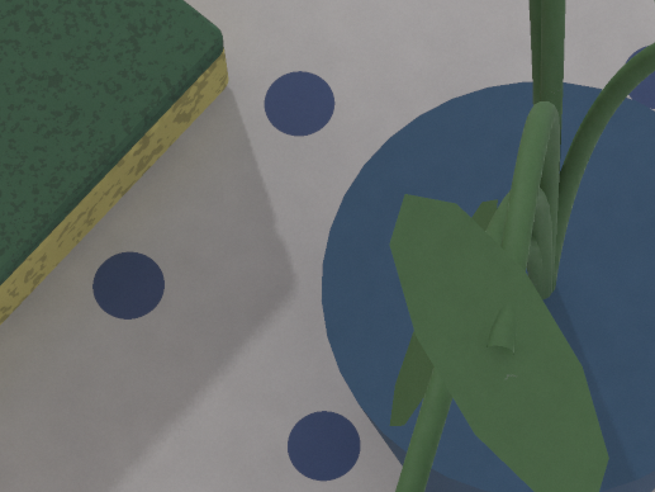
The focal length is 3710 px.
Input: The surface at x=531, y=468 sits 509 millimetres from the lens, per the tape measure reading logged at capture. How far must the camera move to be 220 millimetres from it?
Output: 289 millimetres
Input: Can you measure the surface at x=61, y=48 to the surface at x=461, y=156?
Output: 109 millimetres
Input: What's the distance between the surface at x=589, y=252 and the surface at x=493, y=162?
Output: 26 millimetres
